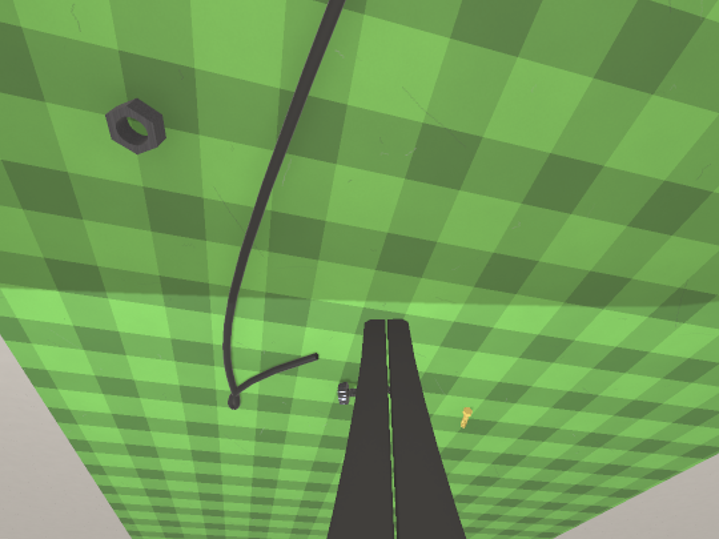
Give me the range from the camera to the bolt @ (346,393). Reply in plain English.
Somewhere near 263 mm.

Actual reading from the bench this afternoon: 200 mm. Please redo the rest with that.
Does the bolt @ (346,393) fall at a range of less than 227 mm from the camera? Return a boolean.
True

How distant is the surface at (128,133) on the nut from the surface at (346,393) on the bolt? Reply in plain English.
Straight line: 147 mm.

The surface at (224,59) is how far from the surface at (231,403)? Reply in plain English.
Straight line: 175 mm.

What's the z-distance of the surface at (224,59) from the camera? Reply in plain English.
Depth: 102 mm.

